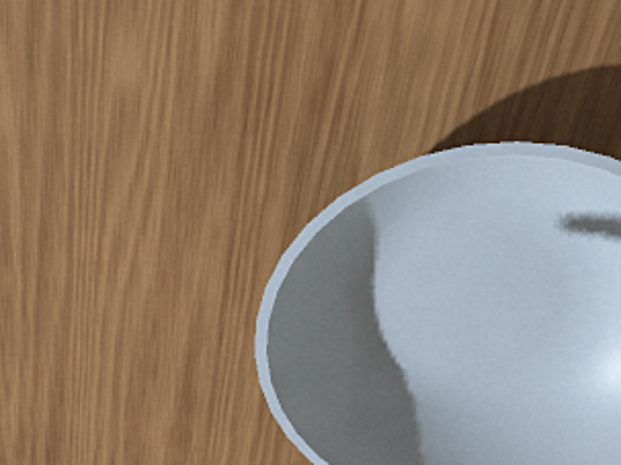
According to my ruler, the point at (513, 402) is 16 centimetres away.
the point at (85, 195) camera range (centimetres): 14.4
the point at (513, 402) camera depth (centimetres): 16
